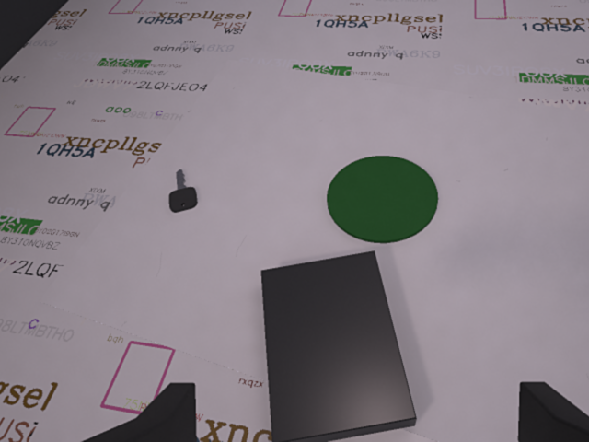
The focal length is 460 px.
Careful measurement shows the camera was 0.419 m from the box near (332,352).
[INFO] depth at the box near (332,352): 0.419 m
